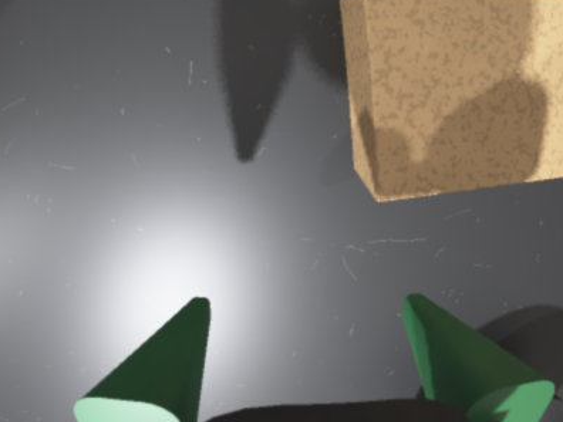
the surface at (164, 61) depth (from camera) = 17.7 cm
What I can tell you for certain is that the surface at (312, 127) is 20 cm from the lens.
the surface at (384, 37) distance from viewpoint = 14.3 cm
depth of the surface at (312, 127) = 20 cm
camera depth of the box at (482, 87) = 15.1 cm
